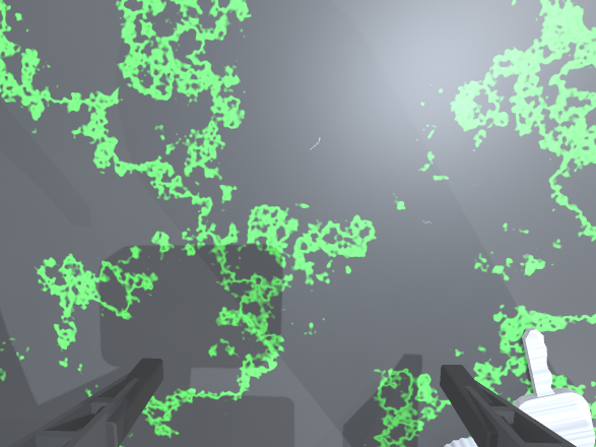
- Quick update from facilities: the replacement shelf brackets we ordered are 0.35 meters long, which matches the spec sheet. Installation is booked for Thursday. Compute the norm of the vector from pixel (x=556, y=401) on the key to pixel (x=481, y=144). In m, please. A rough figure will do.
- 0.1 meters
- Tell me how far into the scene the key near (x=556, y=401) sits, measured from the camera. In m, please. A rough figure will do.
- 0.15 meters
